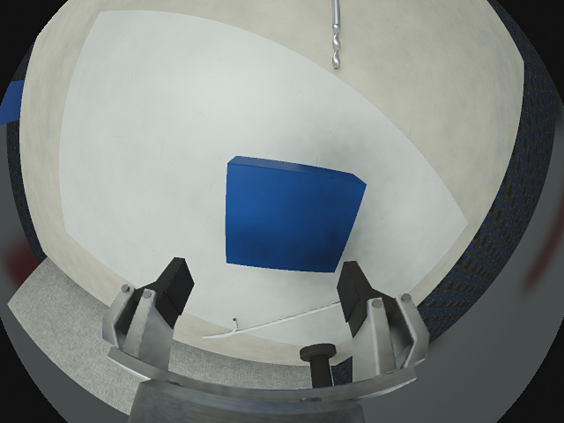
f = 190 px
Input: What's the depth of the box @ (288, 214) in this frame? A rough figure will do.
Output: about 0.16 m
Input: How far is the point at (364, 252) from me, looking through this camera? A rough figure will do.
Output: about 0.23 m
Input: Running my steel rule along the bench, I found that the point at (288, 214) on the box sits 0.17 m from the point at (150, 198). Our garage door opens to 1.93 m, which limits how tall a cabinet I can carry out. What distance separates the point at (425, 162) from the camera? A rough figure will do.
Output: about 0.18 m
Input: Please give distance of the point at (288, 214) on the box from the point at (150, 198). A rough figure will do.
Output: 0.17 m
